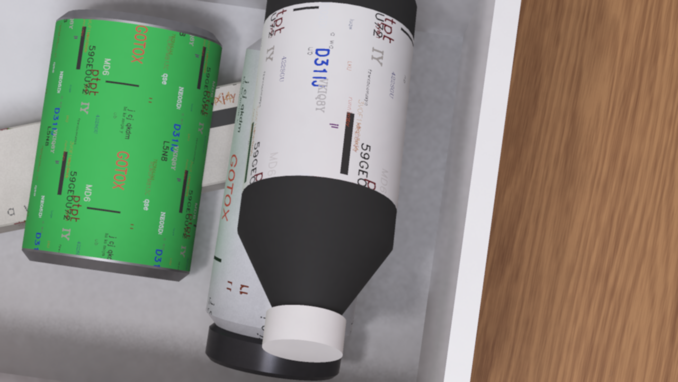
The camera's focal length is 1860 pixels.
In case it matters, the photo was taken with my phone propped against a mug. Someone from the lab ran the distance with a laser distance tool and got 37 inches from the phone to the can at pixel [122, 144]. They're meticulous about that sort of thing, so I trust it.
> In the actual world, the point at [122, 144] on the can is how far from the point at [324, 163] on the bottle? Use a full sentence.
Measured point to point, the point at [122, 144] on the can and the point at [324, 163] on the bottle are 6.4 inches apart.
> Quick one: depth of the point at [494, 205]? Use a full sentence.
Seen from the camera, the point at [494, 205] lies at a depth of 40.5 inches.
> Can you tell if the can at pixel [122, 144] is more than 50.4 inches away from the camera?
No.
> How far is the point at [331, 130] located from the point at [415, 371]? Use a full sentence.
Going straight from the point at [331, 130] to the point at [415, 371] covers 9.4 inches.
